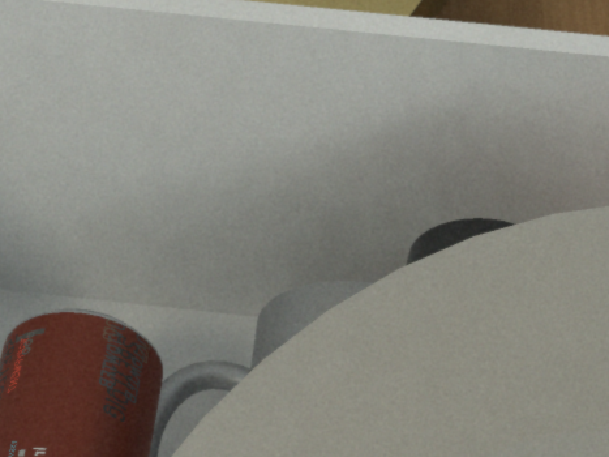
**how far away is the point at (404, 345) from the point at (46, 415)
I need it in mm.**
Somewhere around 113 mm.

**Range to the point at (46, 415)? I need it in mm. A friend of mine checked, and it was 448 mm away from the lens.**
The camera is 448 mm from the point at (46, 415).

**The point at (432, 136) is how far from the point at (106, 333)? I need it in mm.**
I get 121 mm.

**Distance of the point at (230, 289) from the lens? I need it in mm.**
Depth: 572 mm.

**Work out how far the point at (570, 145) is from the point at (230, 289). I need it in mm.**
It comes to 152 mm.

